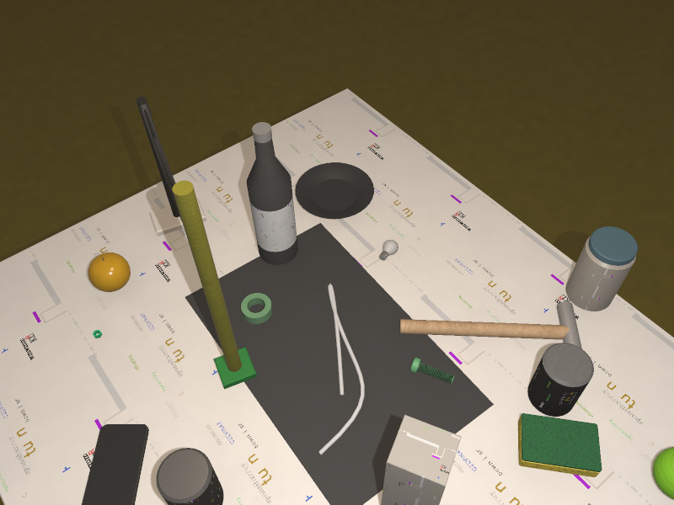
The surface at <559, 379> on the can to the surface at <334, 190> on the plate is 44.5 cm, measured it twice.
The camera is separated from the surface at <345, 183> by 98 cm.
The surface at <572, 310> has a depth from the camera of 81 cm.
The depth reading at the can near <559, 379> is 68 cm.
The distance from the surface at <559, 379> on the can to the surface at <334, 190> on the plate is 44.5 cm.
